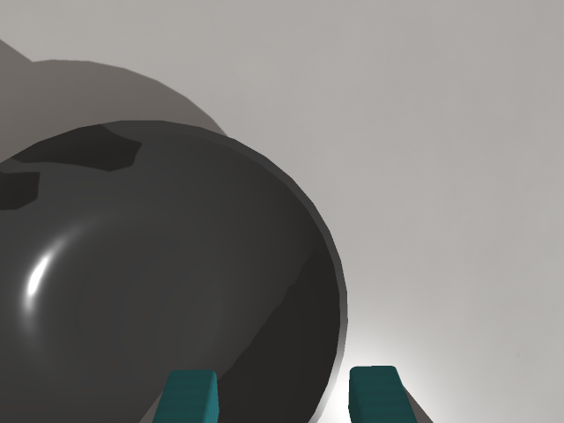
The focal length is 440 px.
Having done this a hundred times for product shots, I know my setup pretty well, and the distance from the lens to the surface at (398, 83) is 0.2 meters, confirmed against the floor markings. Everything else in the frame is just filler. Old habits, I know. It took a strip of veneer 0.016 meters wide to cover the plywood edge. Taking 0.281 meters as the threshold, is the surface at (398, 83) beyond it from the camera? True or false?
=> False.
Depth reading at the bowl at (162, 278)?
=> That's 0.168 meters.
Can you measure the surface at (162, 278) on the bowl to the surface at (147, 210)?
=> Straight line: 0.027 meters.
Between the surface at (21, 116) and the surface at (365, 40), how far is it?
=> 0.139 meters
